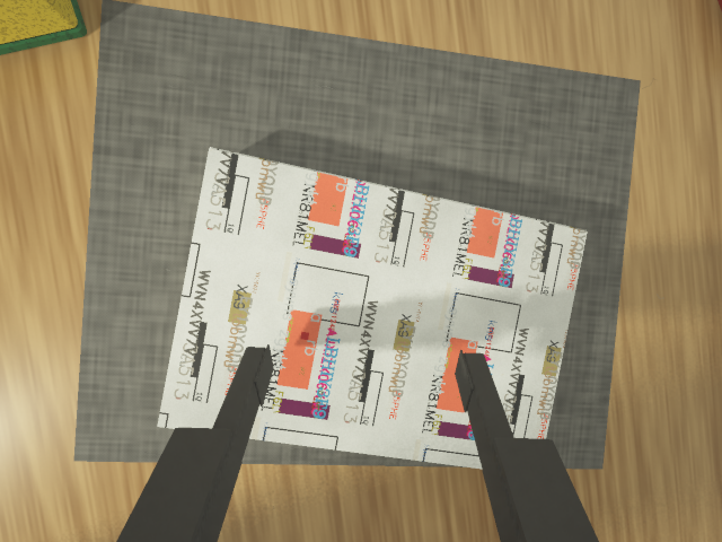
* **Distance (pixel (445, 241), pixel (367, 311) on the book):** 5.6 cm
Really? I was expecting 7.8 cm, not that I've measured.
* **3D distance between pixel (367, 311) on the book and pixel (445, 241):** 5.6 cm
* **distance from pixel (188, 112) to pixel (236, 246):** 8.5 cm
